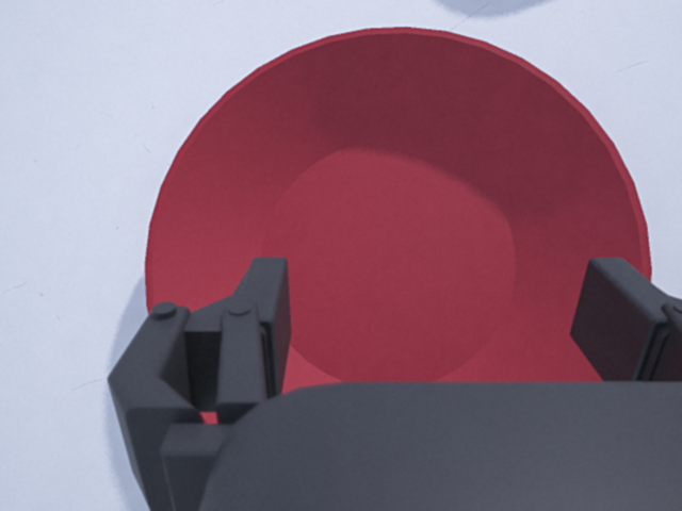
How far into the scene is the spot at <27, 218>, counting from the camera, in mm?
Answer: ~216 millimetres
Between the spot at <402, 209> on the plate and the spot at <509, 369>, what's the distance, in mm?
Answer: ~73 millimetres
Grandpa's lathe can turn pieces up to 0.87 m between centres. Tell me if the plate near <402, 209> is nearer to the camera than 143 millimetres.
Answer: no
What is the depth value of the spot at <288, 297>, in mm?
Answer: ~121 millimetres
